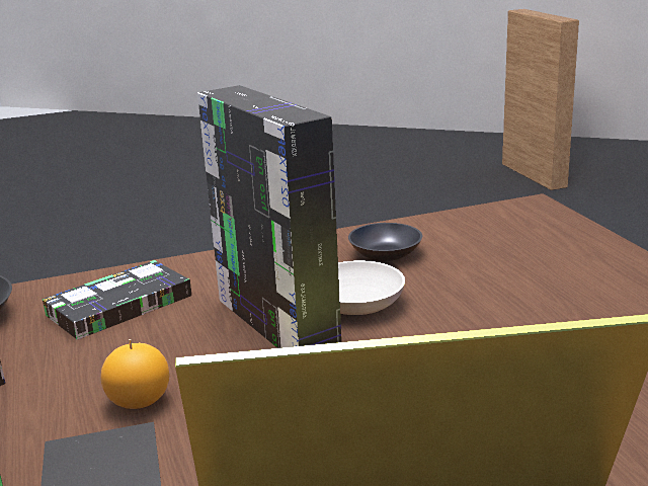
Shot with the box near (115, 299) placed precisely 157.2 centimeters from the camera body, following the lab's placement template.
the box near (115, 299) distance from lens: 157.2 centimeters
